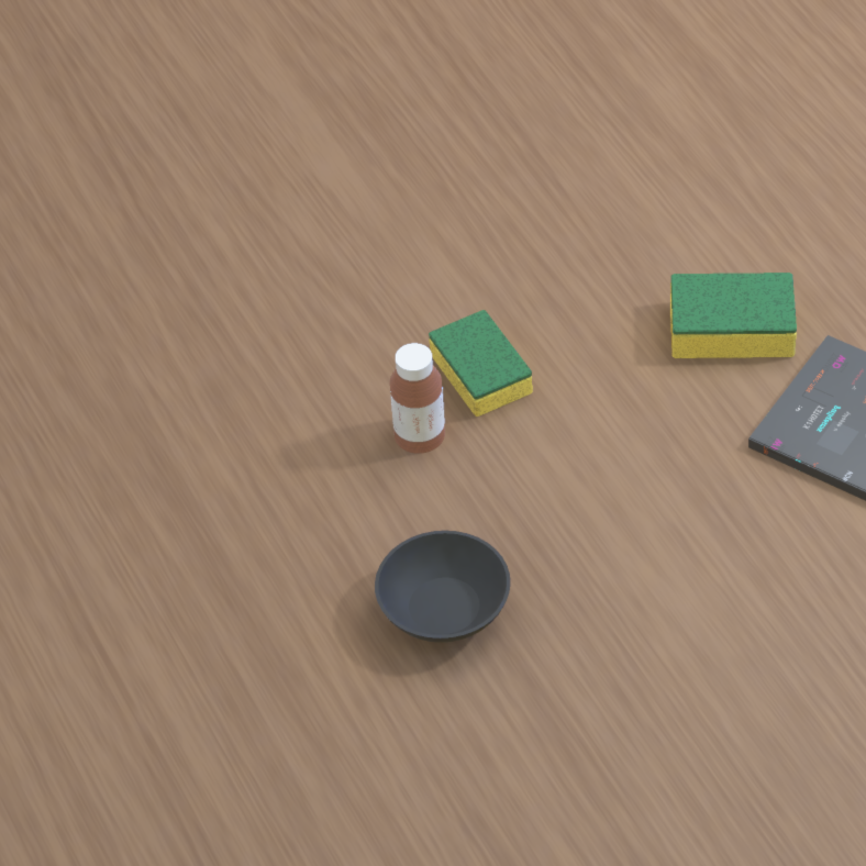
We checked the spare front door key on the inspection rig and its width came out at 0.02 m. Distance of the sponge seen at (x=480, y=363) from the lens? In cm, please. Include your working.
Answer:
Physical span ≈ 6.3 cm
Edges: (451, 383), (508, 342)
Span in pixels = √((508 - 451)² + (383 - 342)²) = 70 px
Focal length ≈ 2820 px
Distance from the camera = focal length × physical span / span in pixels = 2820 × 6.3 / 70 = 253.8 cm
